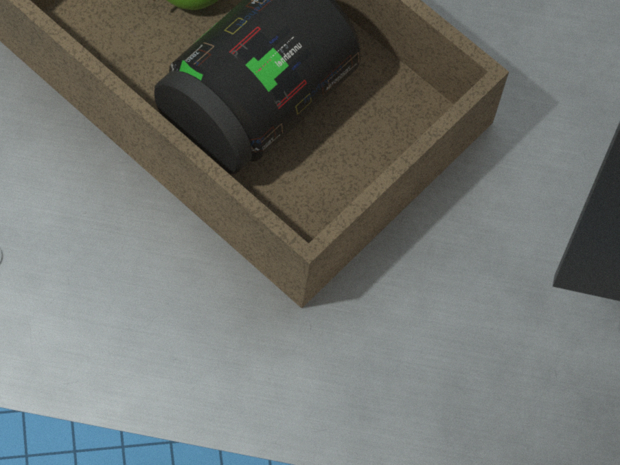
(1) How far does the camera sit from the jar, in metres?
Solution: Along the camera's viewing axis, the jar is 1.48 m out.
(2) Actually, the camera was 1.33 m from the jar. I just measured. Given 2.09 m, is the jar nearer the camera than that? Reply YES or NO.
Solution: YES.
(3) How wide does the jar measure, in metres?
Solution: The width of the jar is 0.08 m.
